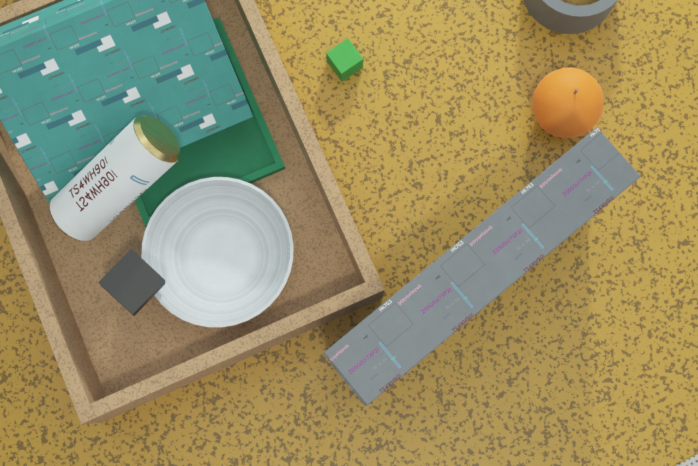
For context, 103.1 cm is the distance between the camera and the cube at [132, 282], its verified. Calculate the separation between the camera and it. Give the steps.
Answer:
Distance ≈ 103.1 cm (your figure)
There's nothing to calculate: the depth is 103.1 cm.
